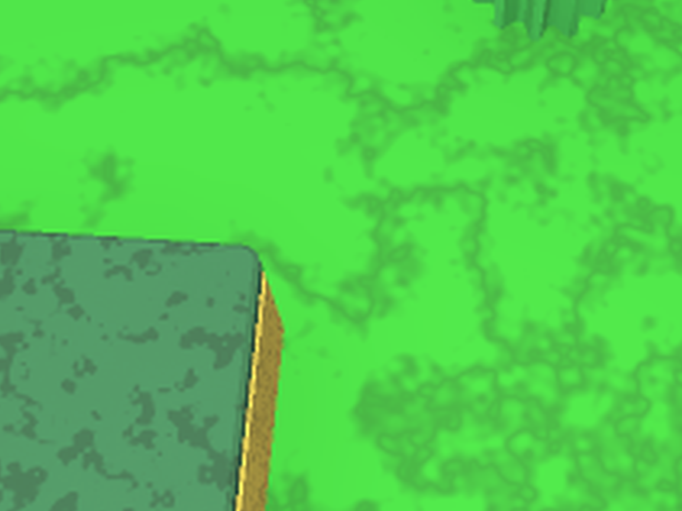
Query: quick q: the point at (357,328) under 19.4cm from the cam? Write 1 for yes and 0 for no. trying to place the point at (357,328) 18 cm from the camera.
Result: 0
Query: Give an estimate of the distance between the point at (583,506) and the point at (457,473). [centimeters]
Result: 2.6
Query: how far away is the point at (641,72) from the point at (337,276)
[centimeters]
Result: 8.6
